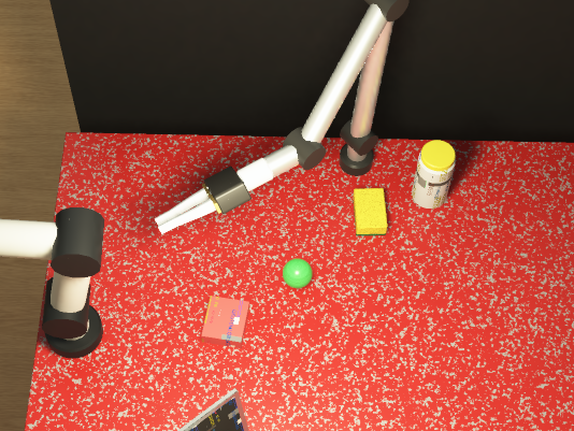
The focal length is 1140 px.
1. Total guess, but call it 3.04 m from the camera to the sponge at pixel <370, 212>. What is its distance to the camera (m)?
~2.22 m.
